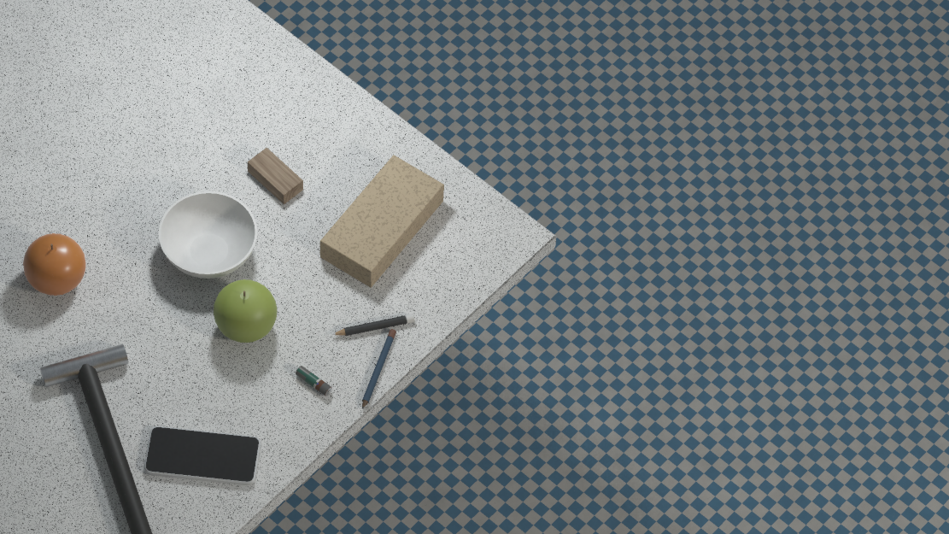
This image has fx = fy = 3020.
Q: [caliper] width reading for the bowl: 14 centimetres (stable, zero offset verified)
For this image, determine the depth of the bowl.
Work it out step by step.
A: Real span = 14.0 cm (as stated)
Opposite edges: (159, 234), (256, 234)
Apparent span = 256 - 159 = 97 px
Distance from the camera = focal length * real span / apparent span = 3020 * 14.0 / 97 = 435.9 cm
